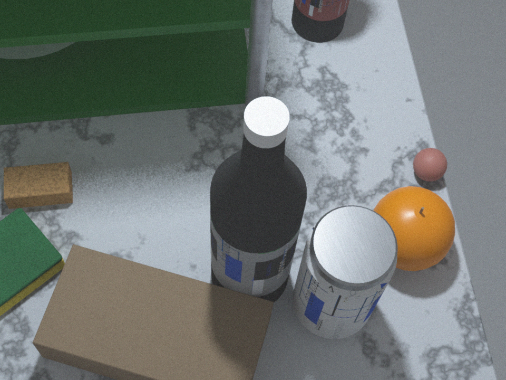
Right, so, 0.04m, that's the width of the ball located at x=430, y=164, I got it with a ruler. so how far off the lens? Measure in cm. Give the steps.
Real span ≈ 4.0 cm (your figure)
Opposite edges: (413, 164), (447, 164)
Span in pixels = 447 − 413 = 34 px
Focal length ≈ 850 px
Distance from the camera = focal length × real span / span in pixels = 850 × 4.0 / 34 = 100.0 cm
